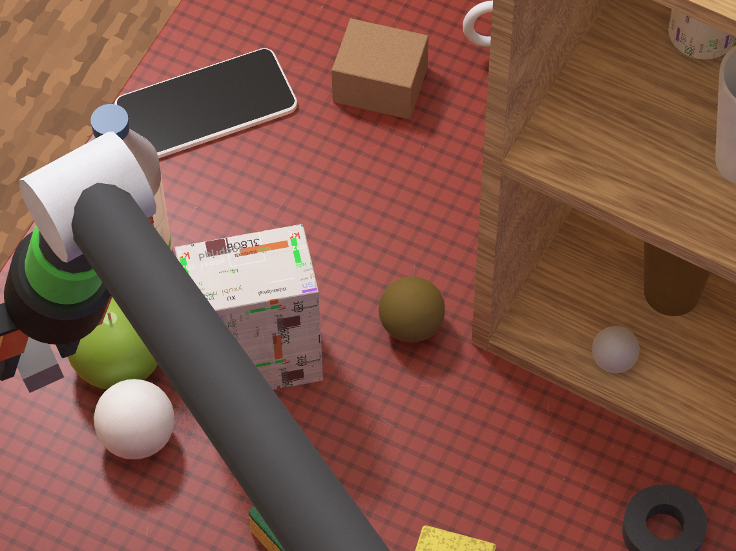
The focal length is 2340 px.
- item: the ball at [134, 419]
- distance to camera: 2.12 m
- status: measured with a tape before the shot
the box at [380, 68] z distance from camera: 2.34 m
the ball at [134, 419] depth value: 2.12 m
